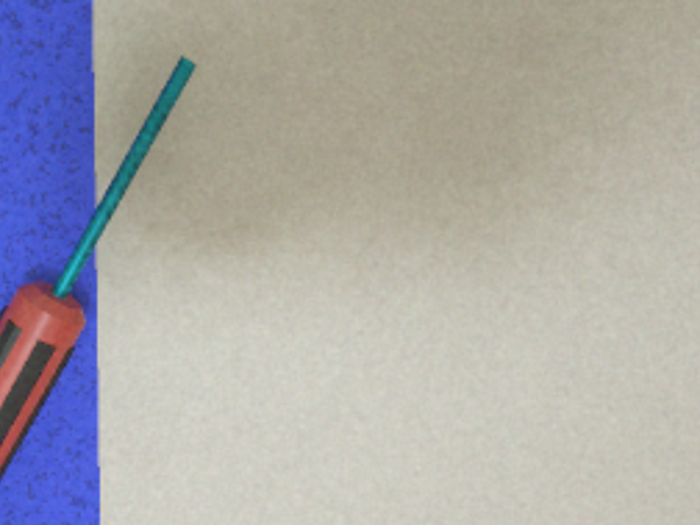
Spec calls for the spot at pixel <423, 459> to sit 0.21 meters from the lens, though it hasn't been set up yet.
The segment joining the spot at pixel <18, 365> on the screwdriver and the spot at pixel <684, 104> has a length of 0.182 meters.
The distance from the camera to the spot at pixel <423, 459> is 0.288 meters.
